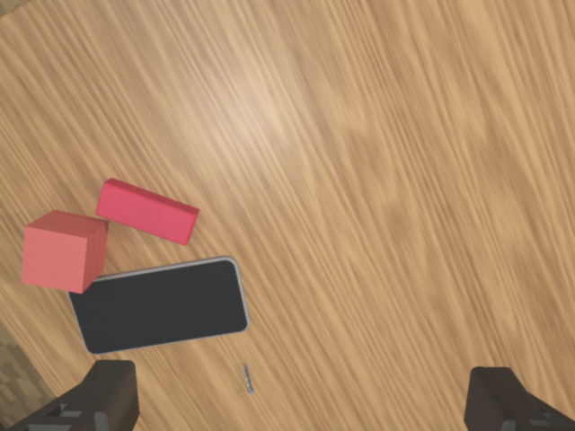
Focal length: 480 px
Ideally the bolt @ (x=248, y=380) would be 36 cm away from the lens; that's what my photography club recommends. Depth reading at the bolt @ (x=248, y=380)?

It's about 45.7 cm away.

